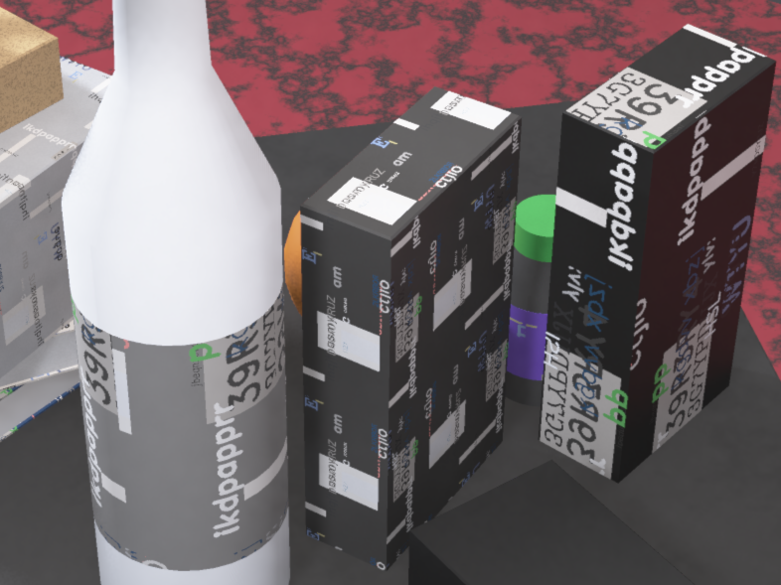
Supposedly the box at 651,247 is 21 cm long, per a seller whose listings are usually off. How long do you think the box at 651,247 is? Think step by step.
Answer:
Depth ≈ 90.6 cm
Edge pixels: (612, 480), (677, 31)
Size in pixels = √((677 - 612)² + (480 - 31)²) = 454 px
Focal length ≈ 2240 px
Physical size = depth · size in pixels / focal length = 90.6 · 454 / 2240 = 18.4 cm
